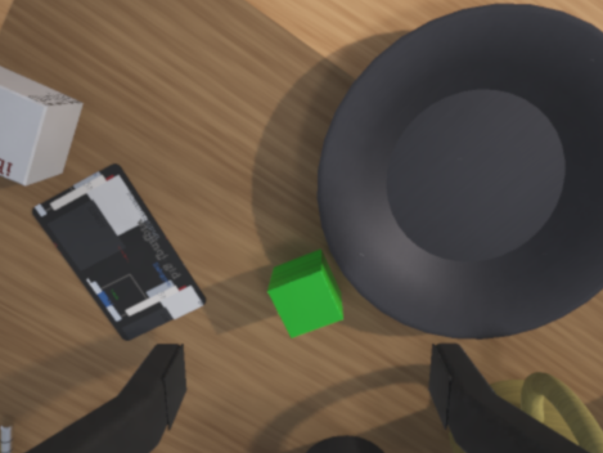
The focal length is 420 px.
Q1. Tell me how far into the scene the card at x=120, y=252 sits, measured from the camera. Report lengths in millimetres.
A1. 223 mm

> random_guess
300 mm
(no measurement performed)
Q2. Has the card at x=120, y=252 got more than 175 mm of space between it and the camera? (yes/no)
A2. Yes

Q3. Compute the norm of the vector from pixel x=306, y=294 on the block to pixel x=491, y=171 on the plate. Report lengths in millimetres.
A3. 104 mm

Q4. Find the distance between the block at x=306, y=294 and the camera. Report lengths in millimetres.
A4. 196 mm

